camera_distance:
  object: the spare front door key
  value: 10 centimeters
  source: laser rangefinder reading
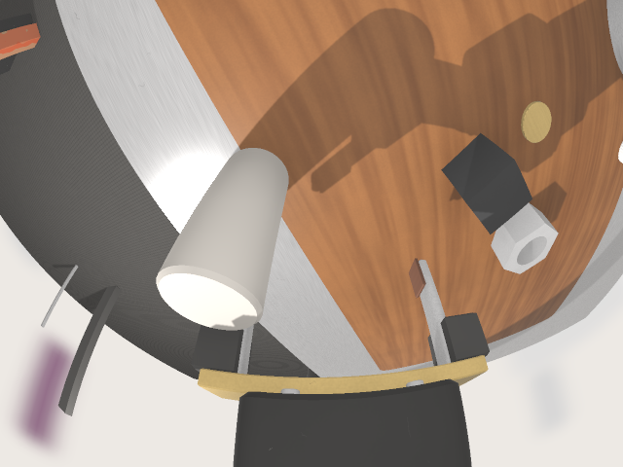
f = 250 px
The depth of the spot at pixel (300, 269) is 15 centimeters.
